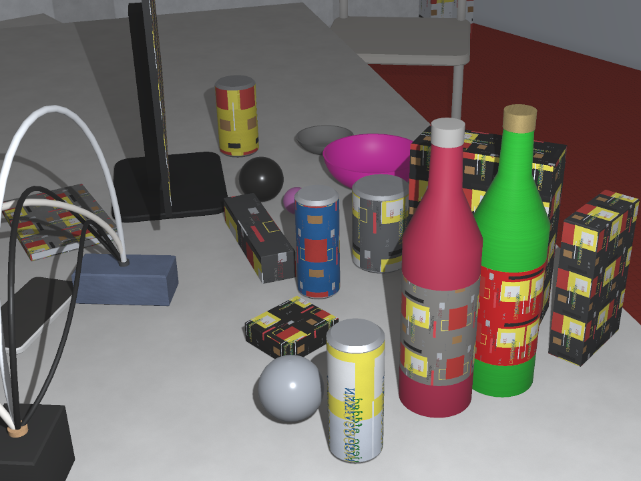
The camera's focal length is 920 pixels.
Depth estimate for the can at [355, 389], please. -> 83 centimeters.
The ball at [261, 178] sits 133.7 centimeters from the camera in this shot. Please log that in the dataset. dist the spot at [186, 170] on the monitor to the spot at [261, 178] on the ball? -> 18 centimeters.
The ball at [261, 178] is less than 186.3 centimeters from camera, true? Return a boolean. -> True
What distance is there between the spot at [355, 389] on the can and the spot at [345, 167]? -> 66.9 centimeters.
